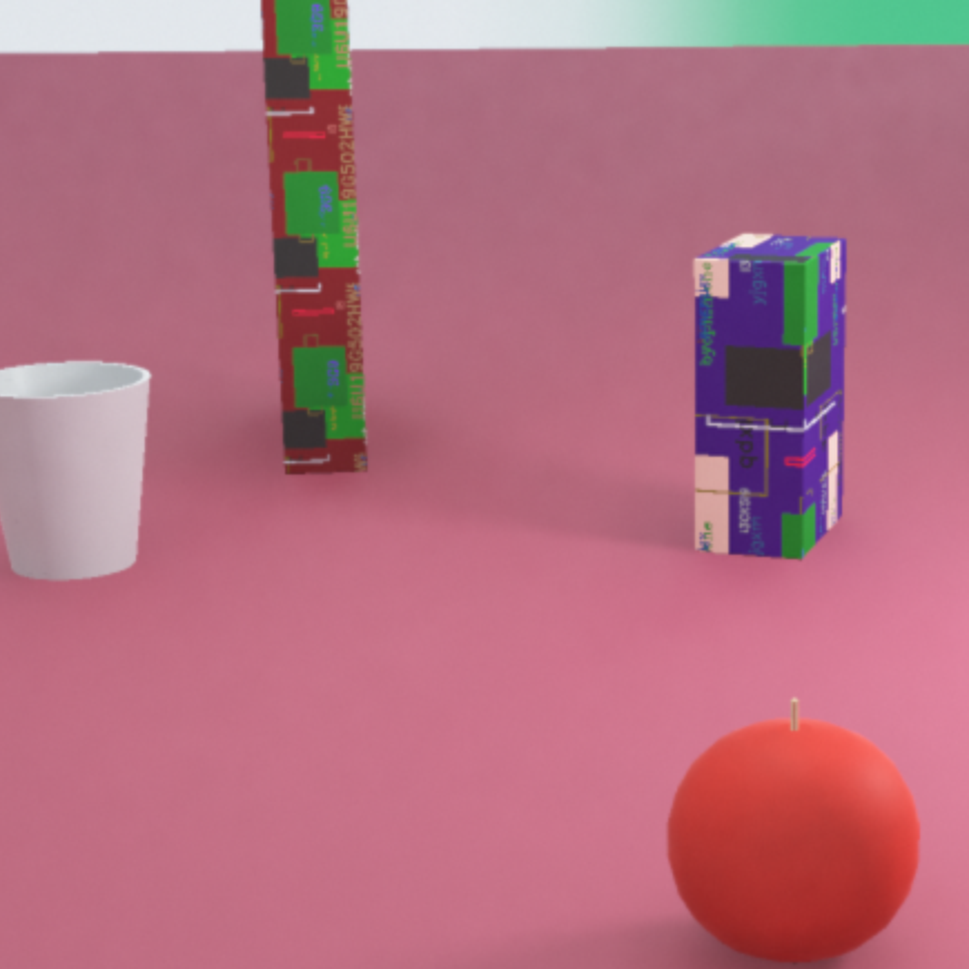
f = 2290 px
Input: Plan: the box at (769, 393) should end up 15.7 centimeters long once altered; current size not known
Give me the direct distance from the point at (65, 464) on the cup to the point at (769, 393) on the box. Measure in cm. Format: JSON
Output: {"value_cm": 36.2}
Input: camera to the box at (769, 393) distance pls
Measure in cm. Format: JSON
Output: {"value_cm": 119.6}
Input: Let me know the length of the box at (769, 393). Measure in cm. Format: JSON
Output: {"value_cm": 17}
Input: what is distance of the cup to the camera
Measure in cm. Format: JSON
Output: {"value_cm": 115.9}
